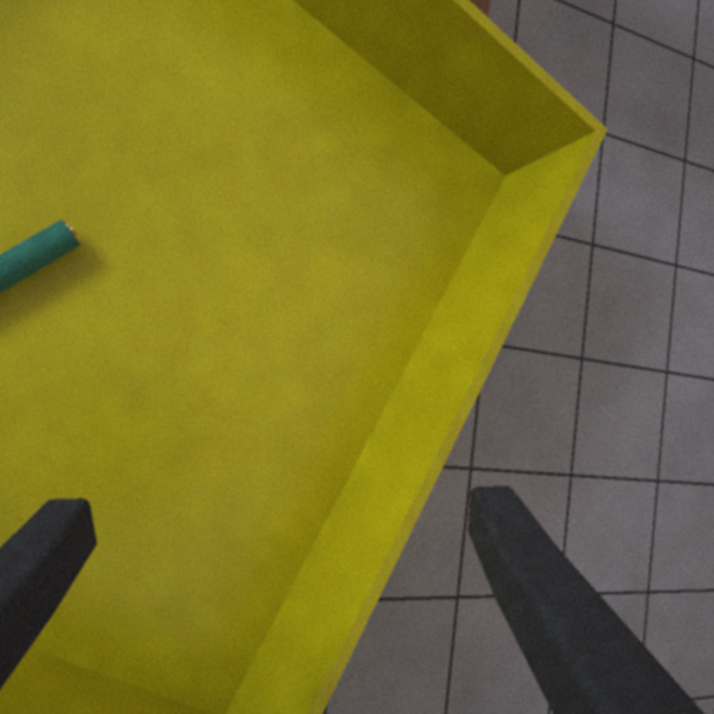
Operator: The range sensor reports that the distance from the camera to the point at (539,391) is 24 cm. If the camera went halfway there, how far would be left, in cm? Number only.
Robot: 12
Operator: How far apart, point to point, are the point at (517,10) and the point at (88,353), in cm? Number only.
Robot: 22
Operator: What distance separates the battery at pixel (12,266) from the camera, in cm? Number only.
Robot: 15.7
